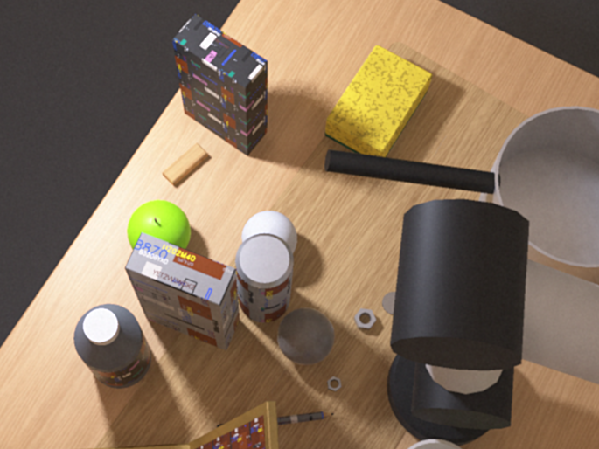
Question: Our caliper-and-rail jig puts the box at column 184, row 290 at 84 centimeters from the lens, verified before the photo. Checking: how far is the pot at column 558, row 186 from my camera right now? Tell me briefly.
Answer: The camera is 107.1 centimeters from the pot at column 558, row 186.

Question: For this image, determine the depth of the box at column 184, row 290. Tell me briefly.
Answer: 84 centimeters from the camera.

